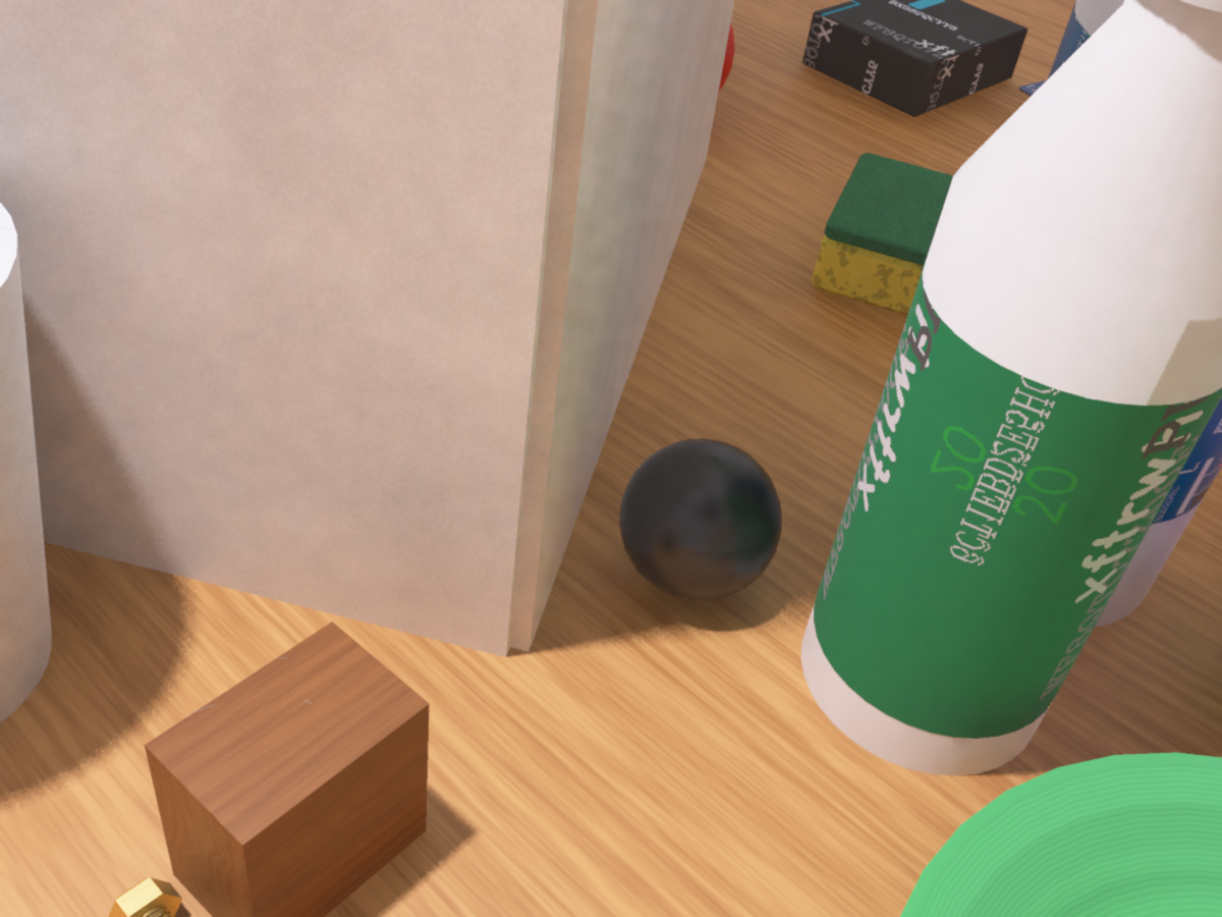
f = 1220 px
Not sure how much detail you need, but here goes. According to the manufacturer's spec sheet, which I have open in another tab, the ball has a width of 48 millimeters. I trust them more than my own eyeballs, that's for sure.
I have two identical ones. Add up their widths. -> It works out to 96 millimeters.
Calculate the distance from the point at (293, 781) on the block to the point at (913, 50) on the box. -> It comes to 555 millimeters.
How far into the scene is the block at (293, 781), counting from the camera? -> The camera is 259 millimeters from the block at (293, 781).
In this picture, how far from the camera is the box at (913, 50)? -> 670 millimeters.
